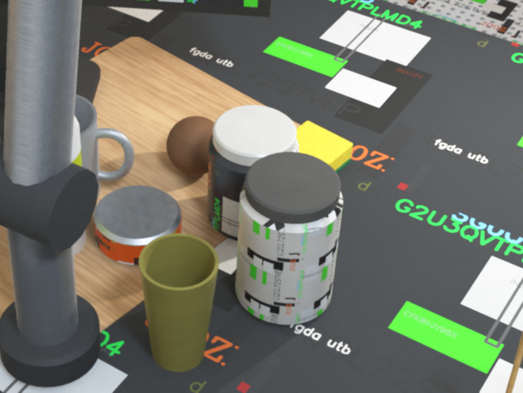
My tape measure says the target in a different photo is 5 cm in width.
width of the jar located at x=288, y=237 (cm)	9
